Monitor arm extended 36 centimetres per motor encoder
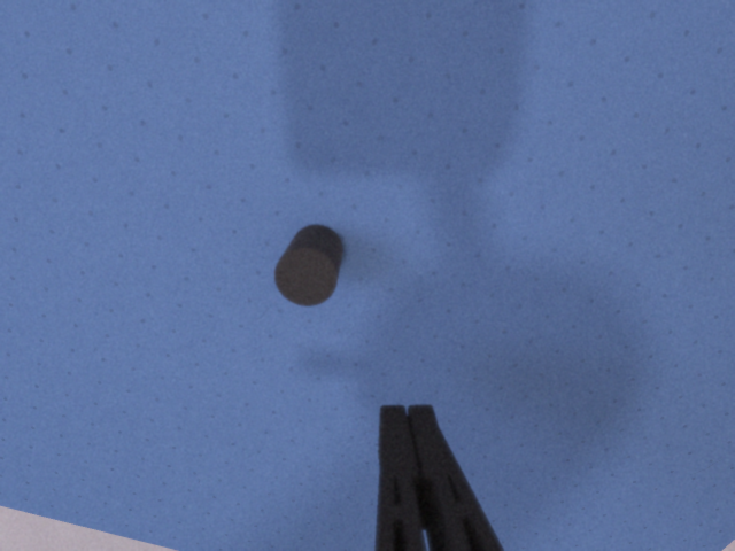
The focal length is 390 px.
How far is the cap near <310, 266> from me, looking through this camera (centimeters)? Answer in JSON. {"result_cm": 10.2}
